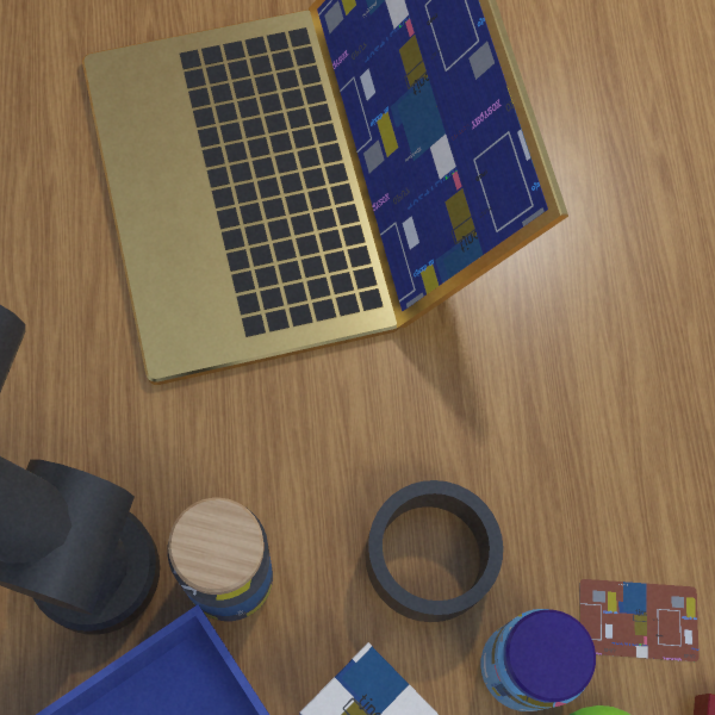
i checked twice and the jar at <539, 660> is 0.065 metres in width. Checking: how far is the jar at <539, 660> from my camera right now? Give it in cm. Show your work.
Real span ≈ 6.5 cm (from the question)
Endpoints: (516, 617), (560, 705)
Span in pixels = √((560 - 516)² + (705 - 617)²) = 98 px
Focal length ≈ 1190 px
Distance from the camera = focal length × real span / span in pixels = 1190 × 6.5 / 98 = 78.9 cm
